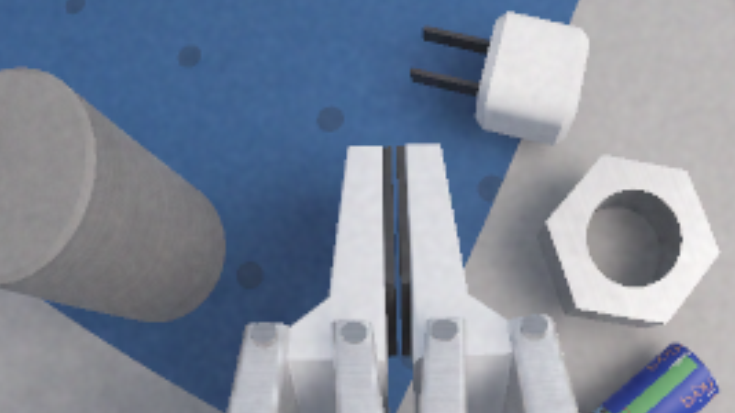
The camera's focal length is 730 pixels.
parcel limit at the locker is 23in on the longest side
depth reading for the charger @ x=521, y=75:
6.8in.
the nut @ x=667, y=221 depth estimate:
6.9in.
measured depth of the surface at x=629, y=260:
7.3in.
